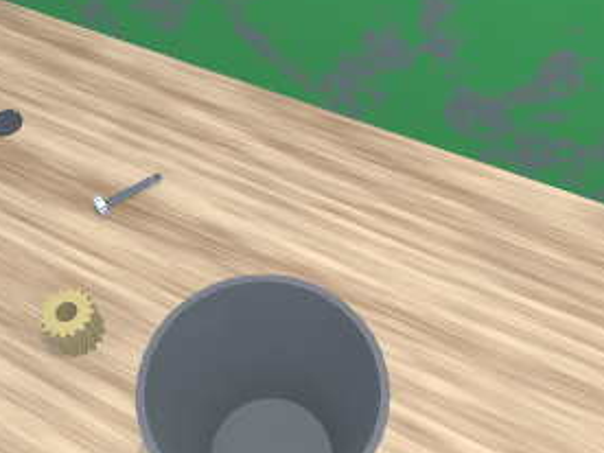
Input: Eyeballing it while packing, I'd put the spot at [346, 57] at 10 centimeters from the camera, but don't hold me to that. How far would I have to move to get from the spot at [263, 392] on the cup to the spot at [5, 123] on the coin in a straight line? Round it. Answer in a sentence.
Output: The vector from the spot at [263, 392] on the cup to the spot at [5, 123] on the coin has a length of 23 centimeters.
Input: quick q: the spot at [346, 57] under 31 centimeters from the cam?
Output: no
